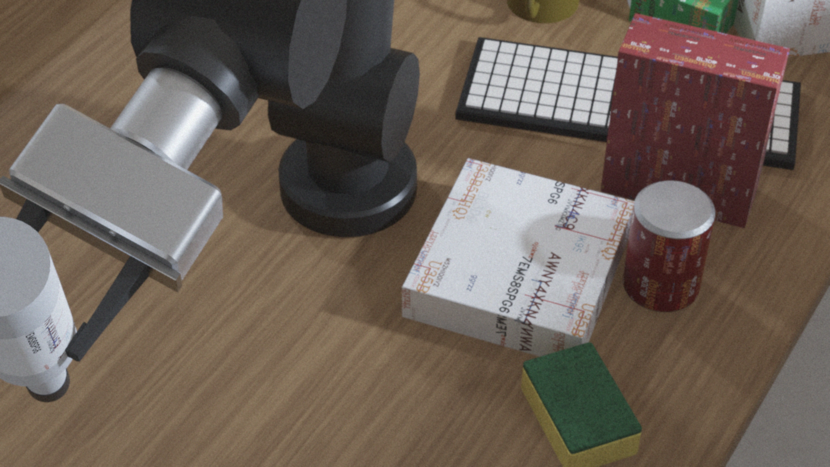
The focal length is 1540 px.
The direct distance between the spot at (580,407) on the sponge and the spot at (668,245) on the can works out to 0.173 m.
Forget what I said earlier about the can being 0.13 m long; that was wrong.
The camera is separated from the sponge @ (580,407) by 1.338 m.
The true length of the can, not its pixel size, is 0.126 m.
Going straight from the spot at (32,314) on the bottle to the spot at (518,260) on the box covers 0.661 m.
